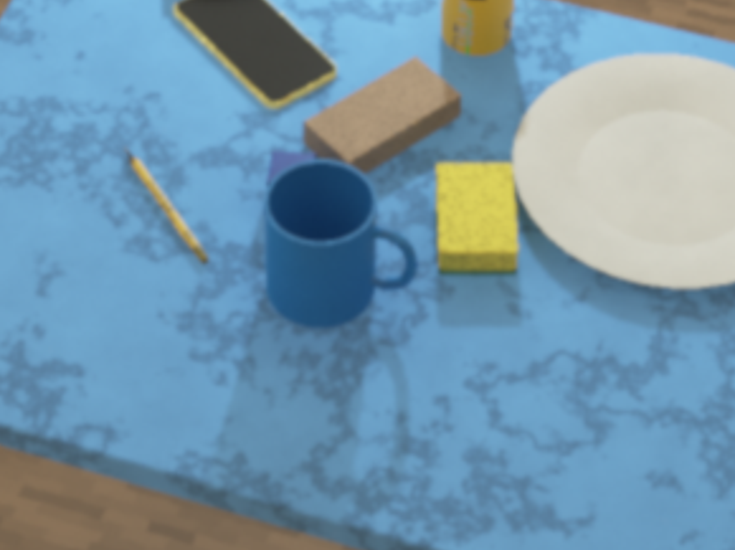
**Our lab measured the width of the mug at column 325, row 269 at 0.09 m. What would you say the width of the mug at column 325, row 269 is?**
0.09 m

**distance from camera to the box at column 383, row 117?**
1.91 m

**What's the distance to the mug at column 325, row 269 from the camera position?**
1.76 m

